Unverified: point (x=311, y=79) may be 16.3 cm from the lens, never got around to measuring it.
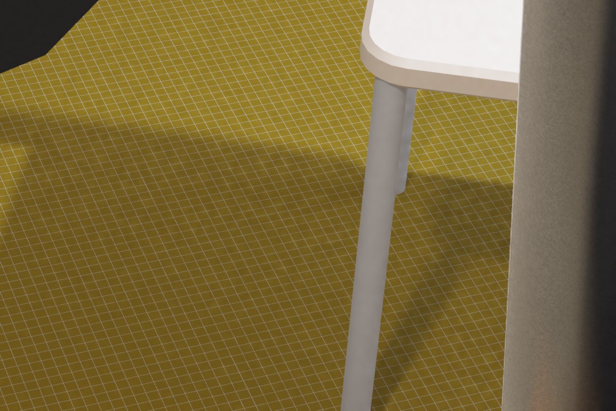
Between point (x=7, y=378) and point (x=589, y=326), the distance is 163.2 cm.
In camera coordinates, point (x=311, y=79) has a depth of 265.8 cm.
